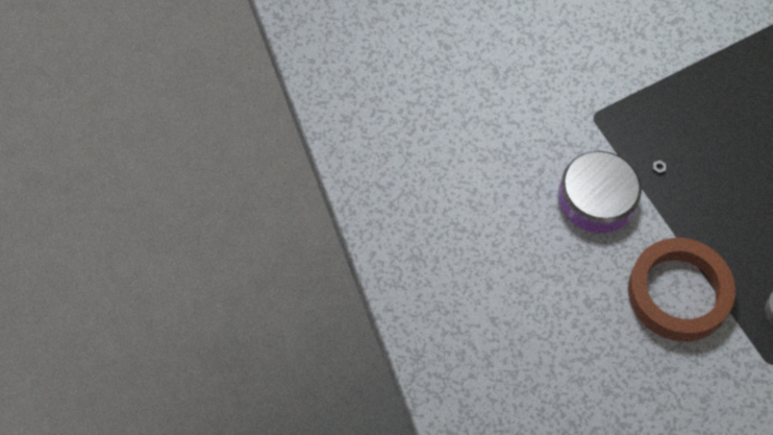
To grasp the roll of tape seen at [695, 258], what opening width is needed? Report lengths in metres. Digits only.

0.11

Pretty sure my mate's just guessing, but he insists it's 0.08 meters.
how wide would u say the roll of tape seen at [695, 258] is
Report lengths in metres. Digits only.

0.11

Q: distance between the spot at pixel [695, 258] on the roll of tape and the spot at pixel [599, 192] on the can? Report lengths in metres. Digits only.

0.12

